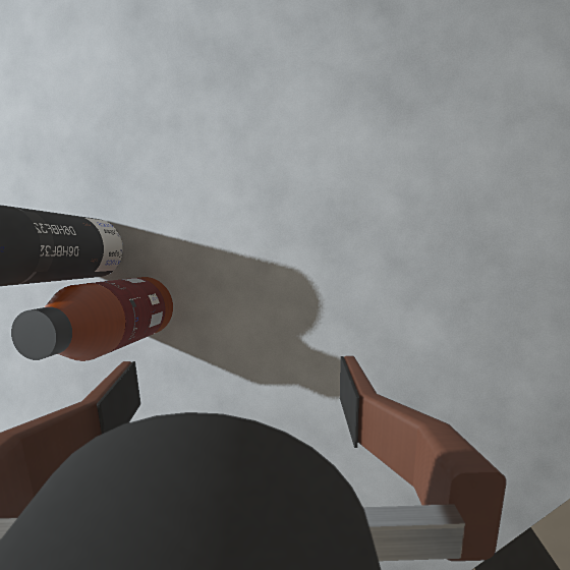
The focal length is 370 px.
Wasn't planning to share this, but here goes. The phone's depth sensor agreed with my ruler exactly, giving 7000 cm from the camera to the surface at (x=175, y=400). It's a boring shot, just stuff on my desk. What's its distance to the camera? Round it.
I think there's been a mix-up: it looks like 34 cm, not 7000 cm.
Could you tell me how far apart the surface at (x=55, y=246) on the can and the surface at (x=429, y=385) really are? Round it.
30 cm
